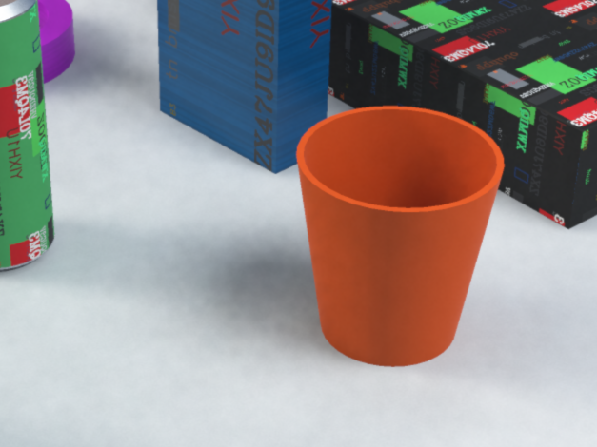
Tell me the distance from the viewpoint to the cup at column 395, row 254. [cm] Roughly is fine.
63 cm
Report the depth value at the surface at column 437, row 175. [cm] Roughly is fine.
69 cm
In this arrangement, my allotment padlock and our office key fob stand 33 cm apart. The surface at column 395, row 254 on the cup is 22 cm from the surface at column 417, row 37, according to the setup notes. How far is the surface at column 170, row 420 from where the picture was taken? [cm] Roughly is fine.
65 cm
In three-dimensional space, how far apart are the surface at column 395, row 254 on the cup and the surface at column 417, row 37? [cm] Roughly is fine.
22 cm
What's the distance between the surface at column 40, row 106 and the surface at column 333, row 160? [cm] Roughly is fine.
14 cm
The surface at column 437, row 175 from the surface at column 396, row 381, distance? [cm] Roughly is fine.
10 cm
